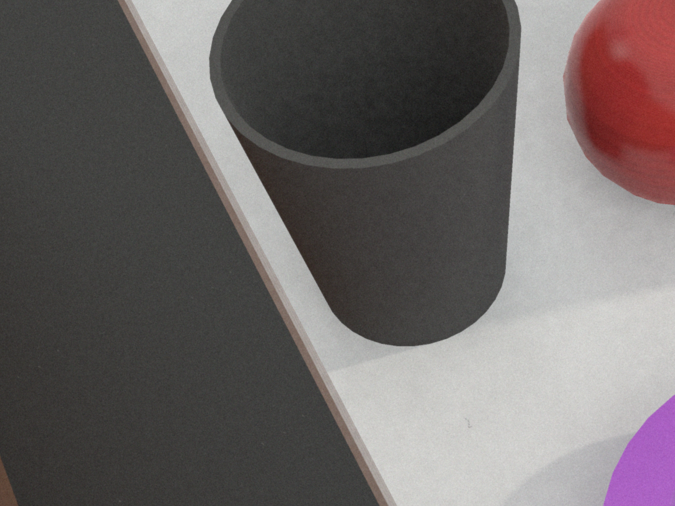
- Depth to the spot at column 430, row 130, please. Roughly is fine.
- 0.53 m
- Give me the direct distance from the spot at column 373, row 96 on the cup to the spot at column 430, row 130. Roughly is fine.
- 0.02 m
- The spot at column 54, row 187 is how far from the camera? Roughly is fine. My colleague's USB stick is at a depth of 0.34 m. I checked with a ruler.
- 1.73 m
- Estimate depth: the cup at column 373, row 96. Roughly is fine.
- 0.52 m
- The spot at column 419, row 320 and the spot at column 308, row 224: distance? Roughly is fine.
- 0.06 m
